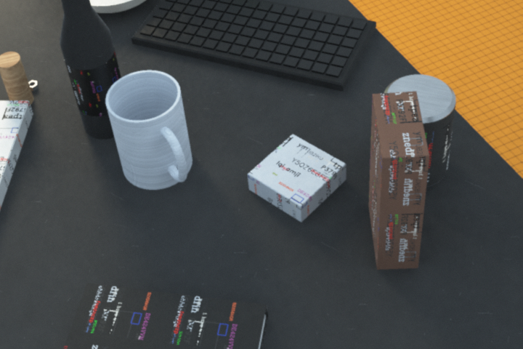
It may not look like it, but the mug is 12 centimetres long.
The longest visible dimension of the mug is 12 centimetres.
